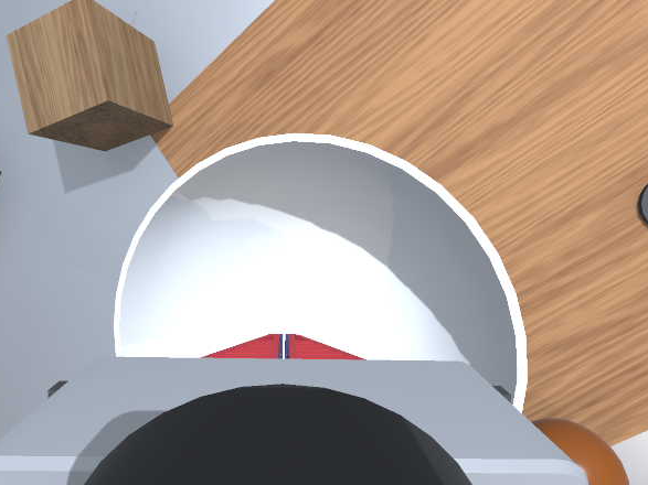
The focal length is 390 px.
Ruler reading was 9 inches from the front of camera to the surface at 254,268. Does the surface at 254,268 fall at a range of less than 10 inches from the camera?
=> Yes.
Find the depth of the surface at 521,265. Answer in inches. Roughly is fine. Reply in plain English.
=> The distance between the lens and the surface at 521,265 is 8 inches.
